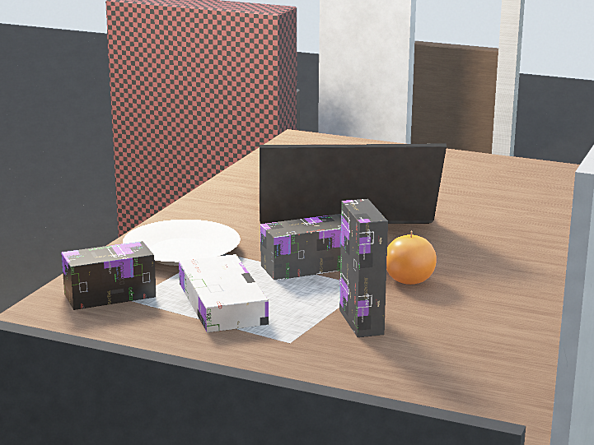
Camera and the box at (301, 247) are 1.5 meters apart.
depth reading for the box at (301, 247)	1.5 meters
